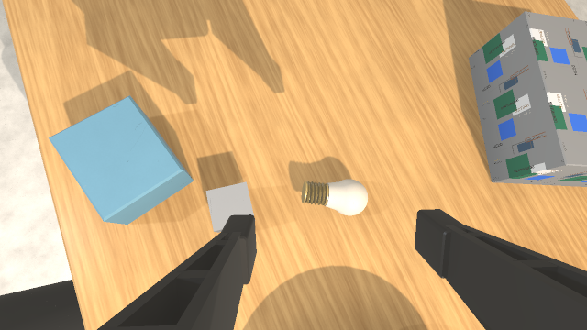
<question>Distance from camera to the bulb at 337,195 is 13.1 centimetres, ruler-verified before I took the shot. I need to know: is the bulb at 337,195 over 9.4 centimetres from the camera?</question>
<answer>Yes.</answer>
